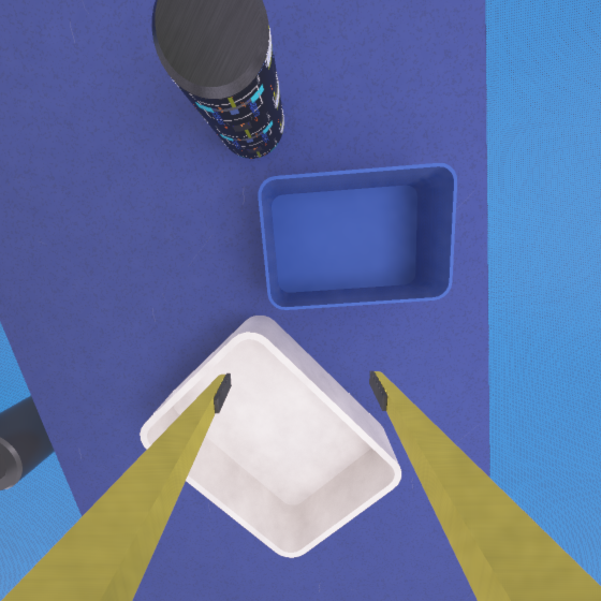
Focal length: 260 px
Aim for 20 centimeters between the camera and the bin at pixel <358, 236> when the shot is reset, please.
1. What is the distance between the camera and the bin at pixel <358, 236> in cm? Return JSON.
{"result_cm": 28.3}
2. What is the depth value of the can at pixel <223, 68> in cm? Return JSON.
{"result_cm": 14.9}
